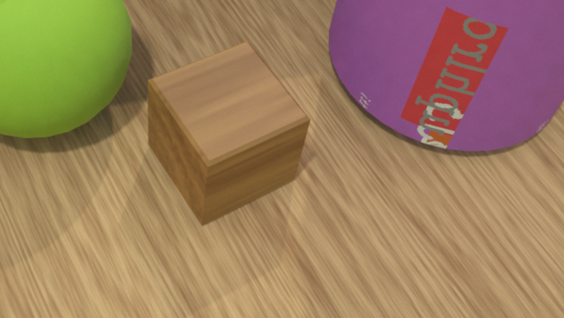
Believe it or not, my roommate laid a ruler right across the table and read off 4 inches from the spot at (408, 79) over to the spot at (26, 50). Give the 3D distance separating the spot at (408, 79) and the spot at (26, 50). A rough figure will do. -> 4 inches
